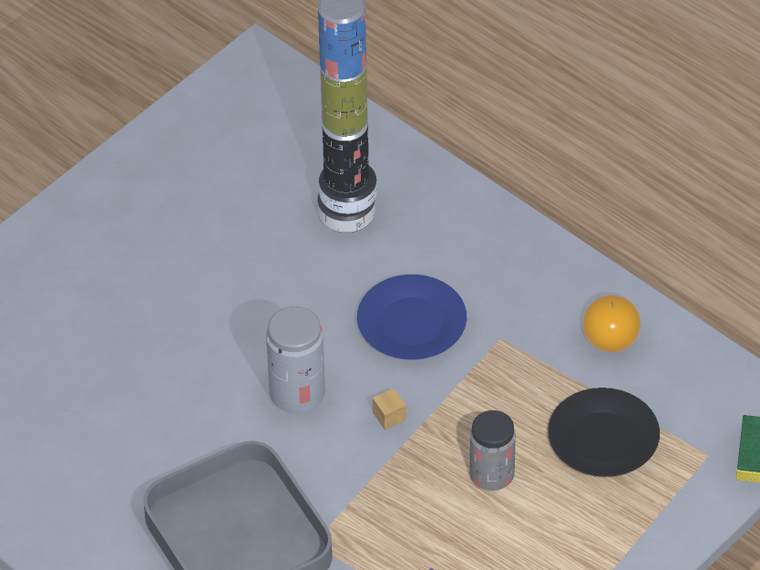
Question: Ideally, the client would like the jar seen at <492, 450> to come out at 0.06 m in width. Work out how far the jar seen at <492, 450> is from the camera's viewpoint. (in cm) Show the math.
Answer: Actual size ≈ 6.0 cm
Endpoints: (471, 449), (514, 451)
Apparent size = sqrt((514 - 471)^2 + (451 - 449)^2) = 43 px
Focal length ≈ 3630 px
Distance = focal length * actual size / apparent size = 3630 * 6.0 / 43 = 506.5 cm
